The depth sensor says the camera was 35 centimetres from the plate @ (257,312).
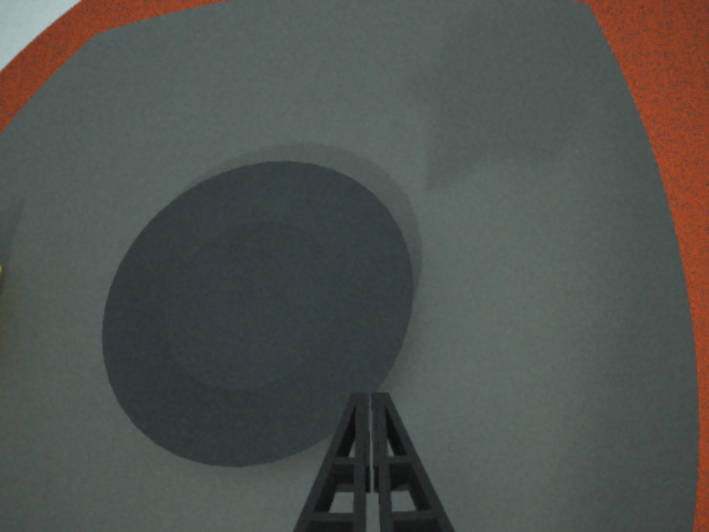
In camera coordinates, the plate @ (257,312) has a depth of 35 centimetres.
